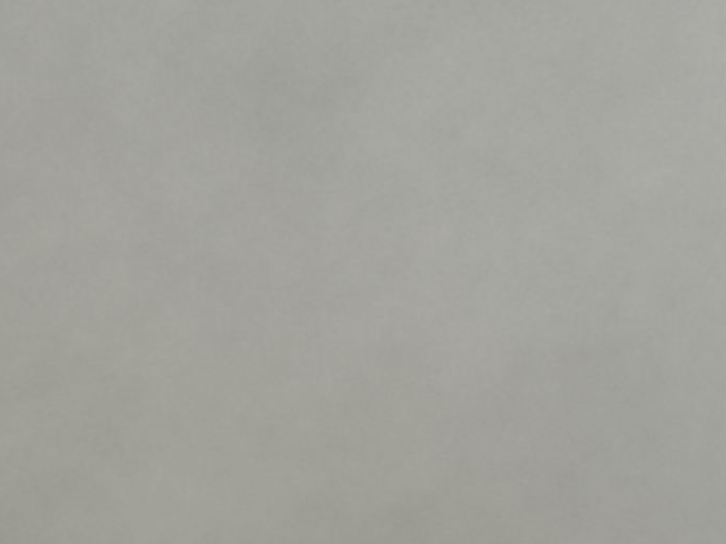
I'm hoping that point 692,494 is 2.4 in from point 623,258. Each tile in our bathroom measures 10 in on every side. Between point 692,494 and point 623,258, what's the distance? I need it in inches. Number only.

2

